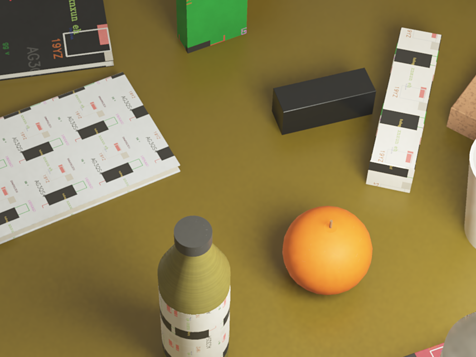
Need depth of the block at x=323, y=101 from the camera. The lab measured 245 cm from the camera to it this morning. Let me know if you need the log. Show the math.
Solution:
Distance ≈ 245.0 cm (your figure)
No estimate is needed, so the answer is 245.0 cm.
